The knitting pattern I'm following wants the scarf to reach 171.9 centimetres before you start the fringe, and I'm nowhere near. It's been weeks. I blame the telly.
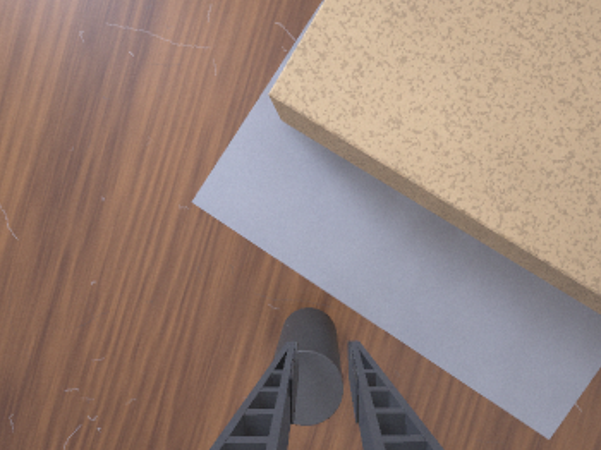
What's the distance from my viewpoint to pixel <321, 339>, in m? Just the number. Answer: 0.144
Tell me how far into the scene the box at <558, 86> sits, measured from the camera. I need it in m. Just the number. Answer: 0.121
